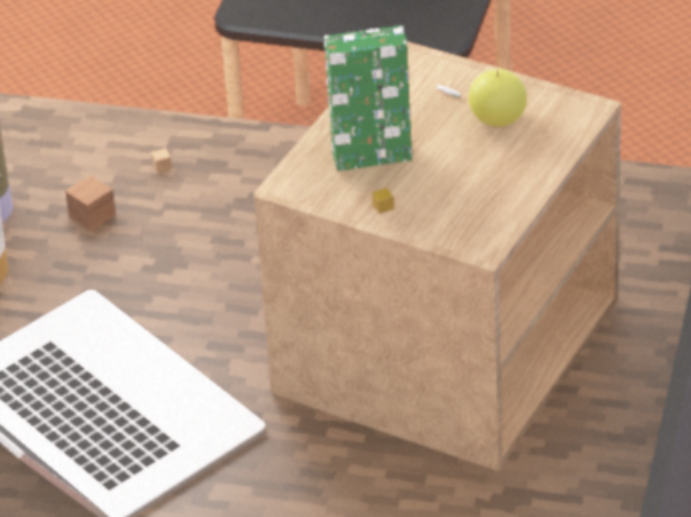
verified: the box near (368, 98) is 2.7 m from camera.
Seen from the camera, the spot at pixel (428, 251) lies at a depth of 2.66 m.
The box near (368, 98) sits 2.7 m from the camera.
